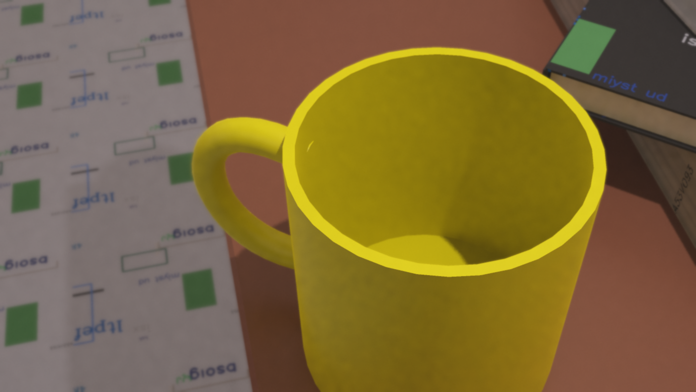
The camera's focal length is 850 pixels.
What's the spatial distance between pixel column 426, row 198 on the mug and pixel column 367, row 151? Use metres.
roughly 0.034m
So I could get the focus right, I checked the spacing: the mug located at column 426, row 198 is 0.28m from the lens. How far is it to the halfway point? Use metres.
That would be 0.14m.
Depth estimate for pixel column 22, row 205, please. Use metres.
1.476m.
